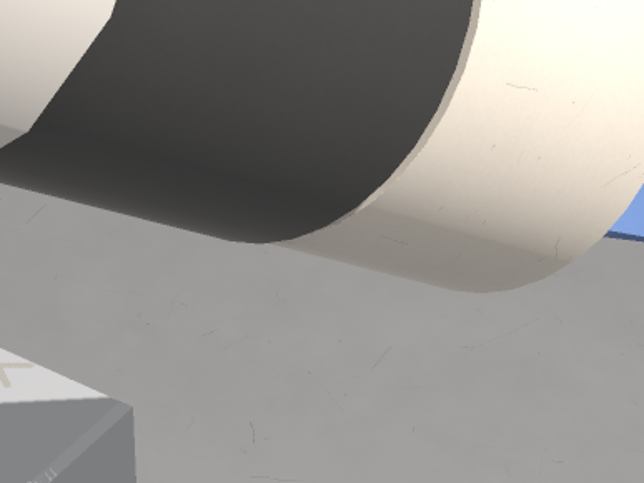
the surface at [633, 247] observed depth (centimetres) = 205.4
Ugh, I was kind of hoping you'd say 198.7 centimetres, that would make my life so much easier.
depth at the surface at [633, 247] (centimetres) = 205.4
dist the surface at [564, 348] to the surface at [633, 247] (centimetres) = 12
